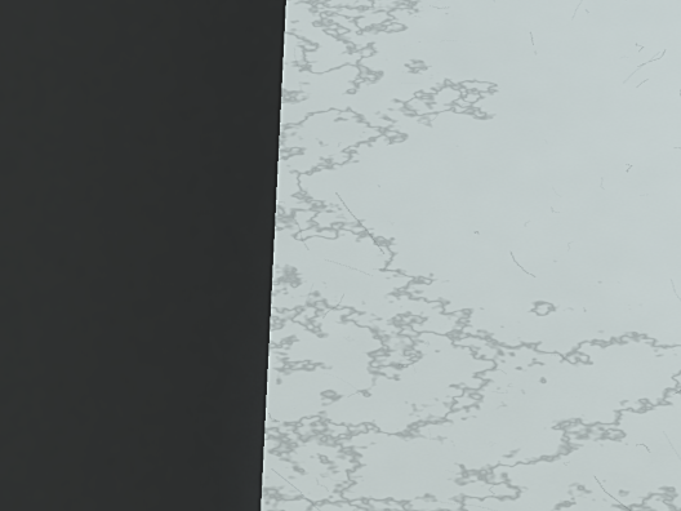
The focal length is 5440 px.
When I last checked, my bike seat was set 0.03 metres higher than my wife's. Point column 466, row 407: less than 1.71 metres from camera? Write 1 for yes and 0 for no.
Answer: 1
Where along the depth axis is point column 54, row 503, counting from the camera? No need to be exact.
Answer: approximately 0.78 metres
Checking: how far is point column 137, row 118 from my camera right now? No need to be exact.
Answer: approximately 0.77 metres
